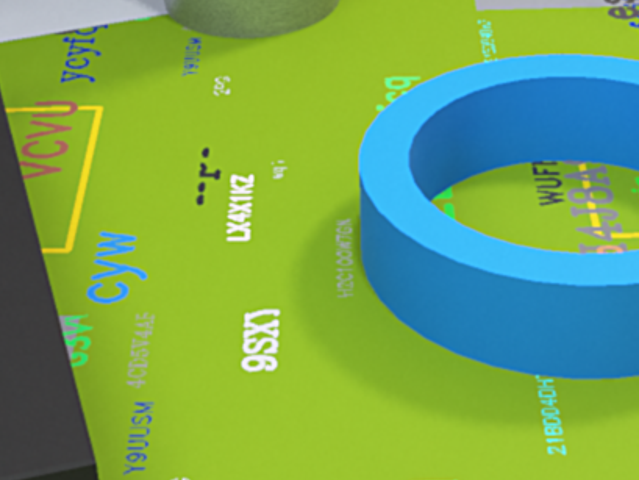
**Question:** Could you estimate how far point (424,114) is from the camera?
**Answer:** 404 mm

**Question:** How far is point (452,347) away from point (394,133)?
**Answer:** 57 mm

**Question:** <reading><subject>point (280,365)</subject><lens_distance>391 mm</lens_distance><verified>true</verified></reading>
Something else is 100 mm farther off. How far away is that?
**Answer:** 491 mm

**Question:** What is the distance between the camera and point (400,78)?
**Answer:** 500 mm

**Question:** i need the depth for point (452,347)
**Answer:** 392 mm

